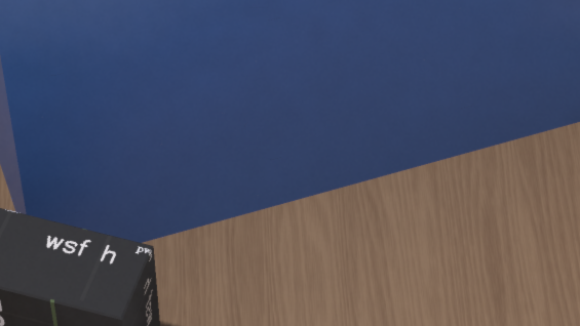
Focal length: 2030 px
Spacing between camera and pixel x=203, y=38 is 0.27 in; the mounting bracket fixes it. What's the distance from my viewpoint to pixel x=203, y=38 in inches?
I think there's been a mix-up: it looks like 33.6 in, not 0.27 in.
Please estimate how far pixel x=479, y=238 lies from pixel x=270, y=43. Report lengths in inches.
6 in
